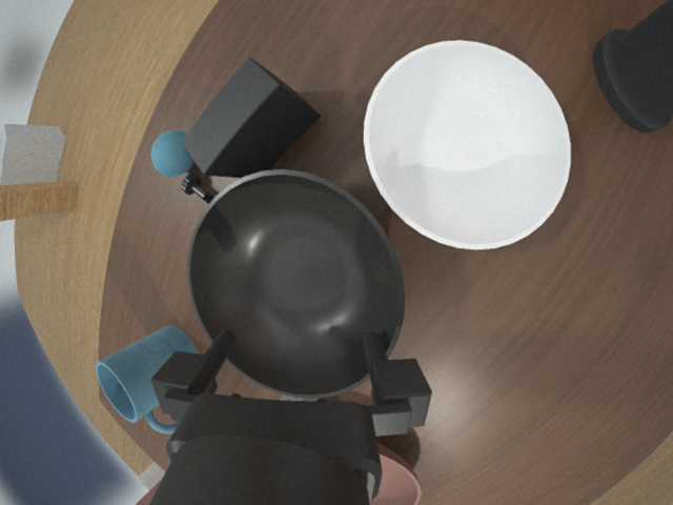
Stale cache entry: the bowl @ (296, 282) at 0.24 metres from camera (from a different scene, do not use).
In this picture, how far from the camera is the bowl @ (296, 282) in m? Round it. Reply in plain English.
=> The camera is separated from the bowl @ (296, 282) by 0.23 metres.
